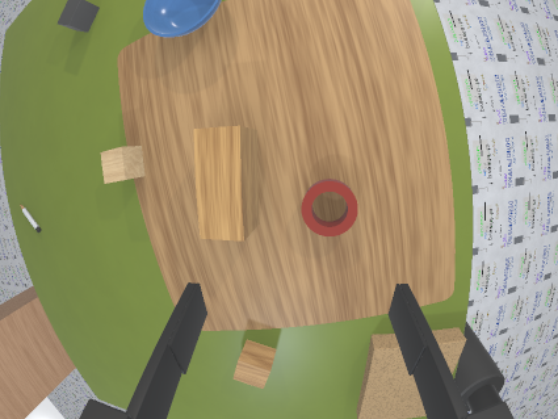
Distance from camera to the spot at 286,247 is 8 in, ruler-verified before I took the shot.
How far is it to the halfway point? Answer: It works out to 4 in.
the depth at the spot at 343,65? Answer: 6.5 in.
